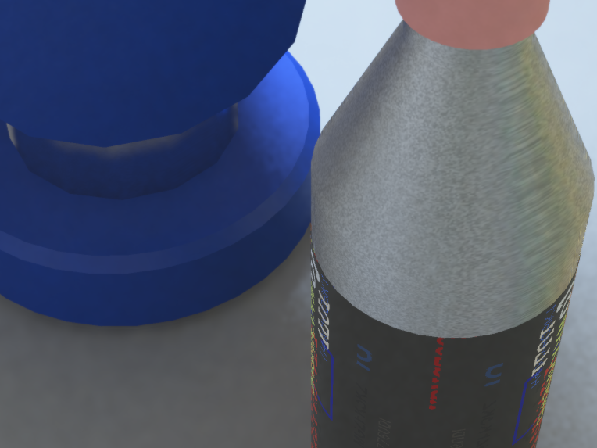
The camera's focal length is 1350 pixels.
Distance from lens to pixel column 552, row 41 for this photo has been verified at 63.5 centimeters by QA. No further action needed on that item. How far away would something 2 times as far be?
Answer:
127 centimeters
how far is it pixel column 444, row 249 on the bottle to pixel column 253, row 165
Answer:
21 centimeters
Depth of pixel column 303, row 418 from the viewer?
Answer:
49.8 centimeters
